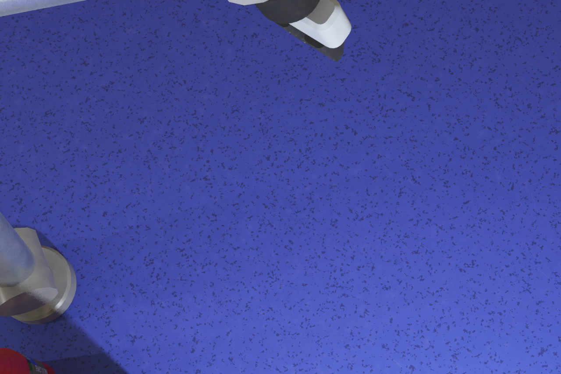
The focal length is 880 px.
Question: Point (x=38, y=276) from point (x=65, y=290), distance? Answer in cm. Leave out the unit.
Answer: 8.9

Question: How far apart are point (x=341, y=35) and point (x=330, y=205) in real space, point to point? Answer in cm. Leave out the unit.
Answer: 46.8

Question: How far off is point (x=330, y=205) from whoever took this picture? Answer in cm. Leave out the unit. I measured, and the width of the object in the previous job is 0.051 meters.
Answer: 131.3

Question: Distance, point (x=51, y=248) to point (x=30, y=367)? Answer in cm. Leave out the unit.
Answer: 19.9

